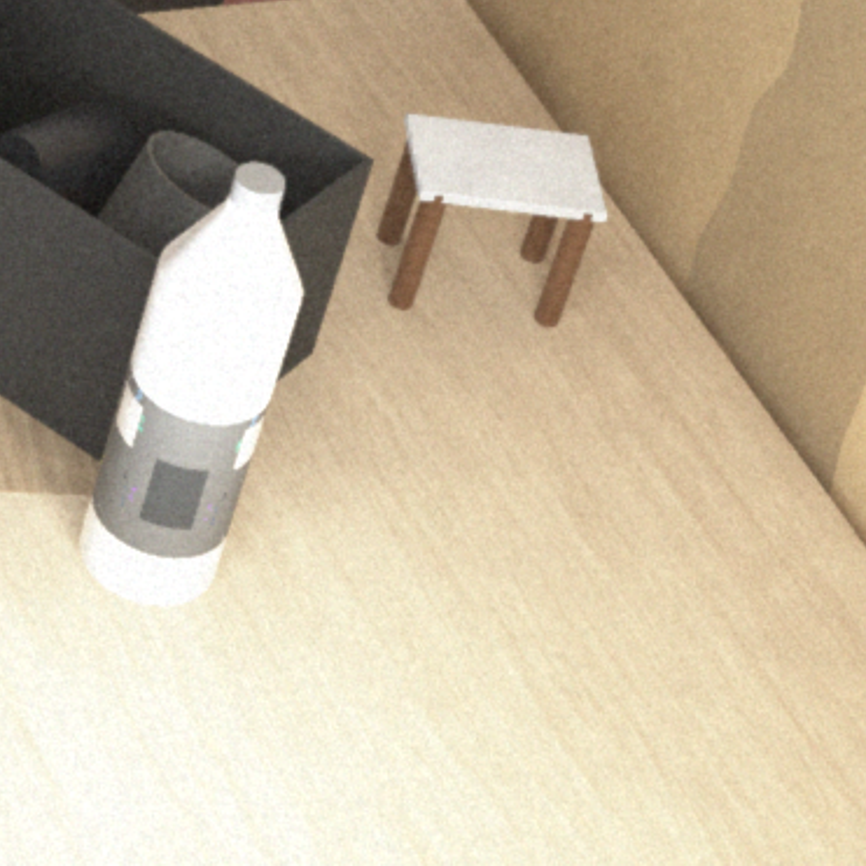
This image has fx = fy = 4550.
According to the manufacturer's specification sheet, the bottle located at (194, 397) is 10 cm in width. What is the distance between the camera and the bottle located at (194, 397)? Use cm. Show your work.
Actual span ≈ 10.0 cm (given)
Endpoints: (131, 362), (267, 402)
Span in pixels = √((267 - 131)² + (402 - 362)²) = 142 px
Distance = focal length × actual span / span in pixels = 4550 × 10.0 / 142 = 320.4 cm
